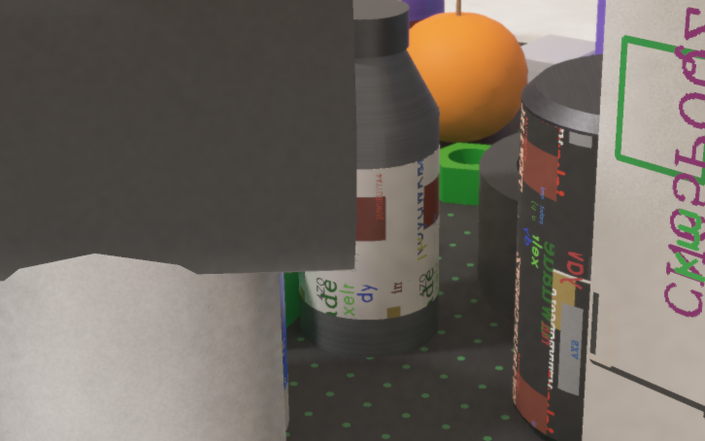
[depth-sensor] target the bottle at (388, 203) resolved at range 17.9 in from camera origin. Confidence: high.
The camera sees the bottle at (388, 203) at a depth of 17.9 in.
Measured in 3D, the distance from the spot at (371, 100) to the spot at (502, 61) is 8.4 in.
